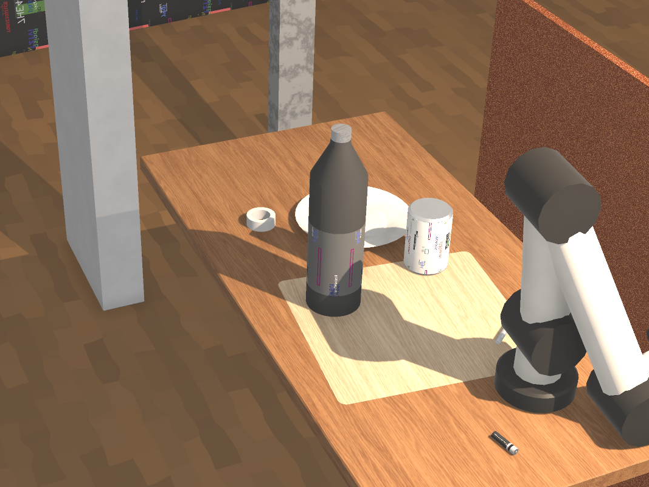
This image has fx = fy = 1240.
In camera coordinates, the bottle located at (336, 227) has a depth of 1.86 metres.
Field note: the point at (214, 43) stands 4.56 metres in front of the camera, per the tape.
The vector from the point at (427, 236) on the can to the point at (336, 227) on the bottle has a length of 0.21 metres.
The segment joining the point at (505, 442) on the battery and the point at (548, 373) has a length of 0.12 metres.
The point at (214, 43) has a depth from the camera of 4.56 metres.
